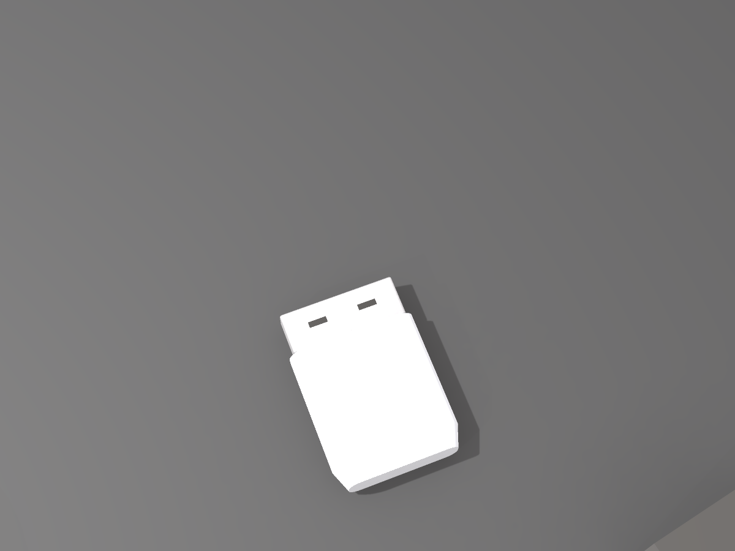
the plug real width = 35 mm
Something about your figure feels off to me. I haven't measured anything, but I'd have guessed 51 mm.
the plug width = 35 mm
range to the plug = 322 mm
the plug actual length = 51 mm
